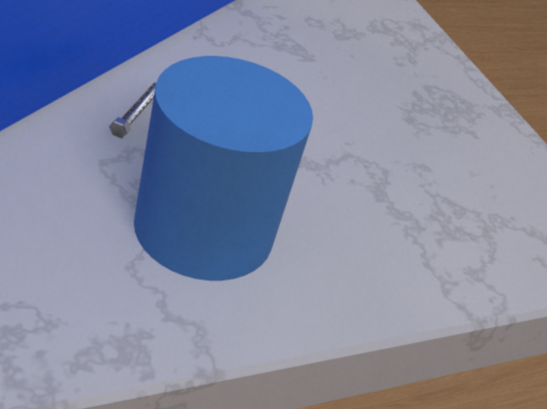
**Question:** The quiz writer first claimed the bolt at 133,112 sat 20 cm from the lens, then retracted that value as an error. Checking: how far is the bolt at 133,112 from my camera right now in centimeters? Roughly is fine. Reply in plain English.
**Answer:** Relative to the camera, the bolt at 133,112 sits at a depth of 30 cm.

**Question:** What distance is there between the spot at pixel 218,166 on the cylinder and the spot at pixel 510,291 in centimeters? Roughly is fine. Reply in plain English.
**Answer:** The straight-line distance between the spot at pixel 218,166 on the cylinder and the spot at pixel 510,291 is 12 cm.

